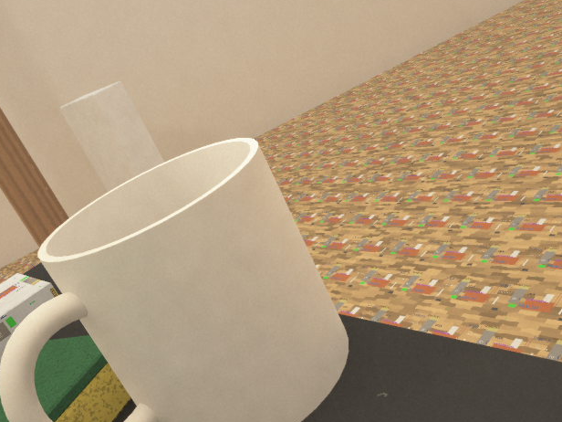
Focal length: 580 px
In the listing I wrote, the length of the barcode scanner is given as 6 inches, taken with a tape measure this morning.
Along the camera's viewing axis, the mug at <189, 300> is 7.2 inches out.
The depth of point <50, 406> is 9.2 inches.
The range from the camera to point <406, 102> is 120.9 inches.
